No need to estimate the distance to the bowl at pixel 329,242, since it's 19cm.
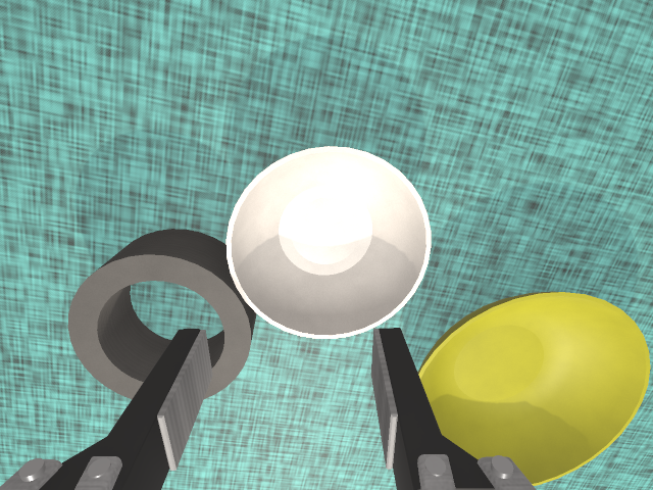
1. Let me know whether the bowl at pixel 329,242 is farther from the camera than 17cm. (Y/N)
Y
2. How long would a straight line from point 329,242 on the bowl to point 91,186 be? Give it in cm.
roughly 12cm
